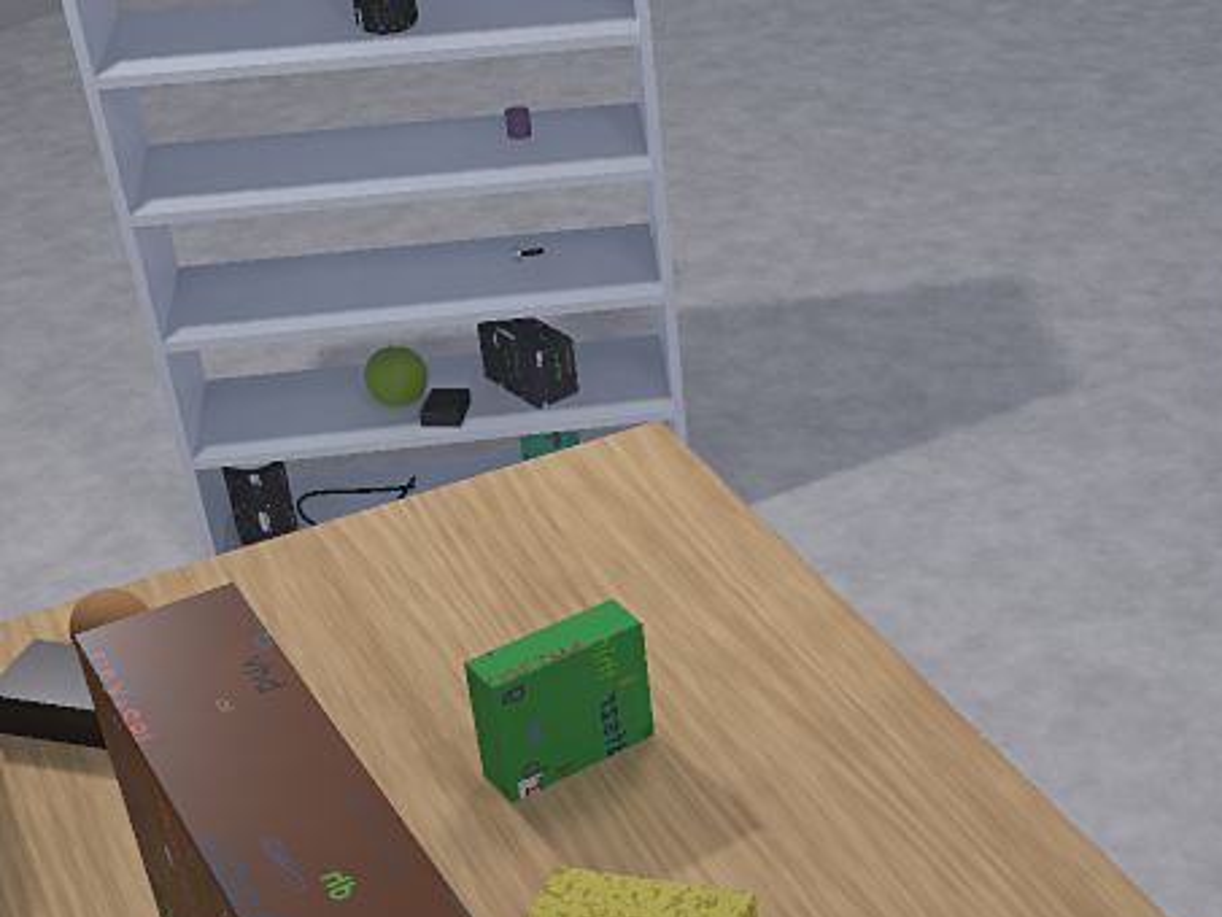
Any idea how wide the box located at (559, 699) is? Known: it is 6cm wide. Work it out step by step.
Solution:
Physical size ≈ 6.0 cm (your figure)
There's nothing to calculate: the width is 6.0 cm.
